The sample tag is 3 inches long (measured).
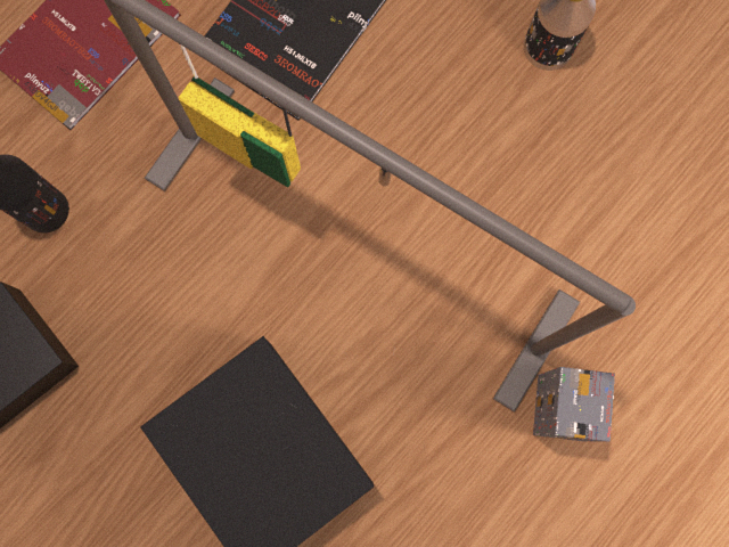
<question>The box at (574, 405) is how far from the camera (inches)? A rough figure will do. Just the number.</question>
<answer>39</answer>
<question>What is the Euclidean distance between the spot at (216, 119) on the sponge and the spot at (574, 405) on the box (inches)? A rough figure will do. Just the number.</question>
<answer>19</answer>
